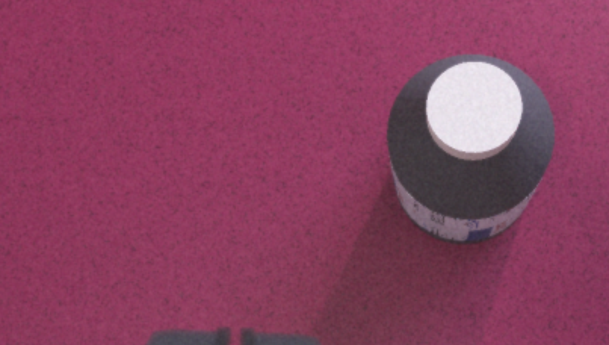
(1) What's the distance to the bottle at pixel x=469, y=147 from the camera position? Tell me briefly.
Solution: It's about 14.1 in away.
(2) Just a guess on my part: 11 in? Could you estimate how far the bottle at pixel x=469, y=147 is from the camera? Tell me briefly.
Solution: It's about 14.1 in away.
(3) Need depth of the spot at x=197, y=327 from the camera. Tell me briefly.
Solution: The spot at x=197, y=327 sits about 19.4 in away.
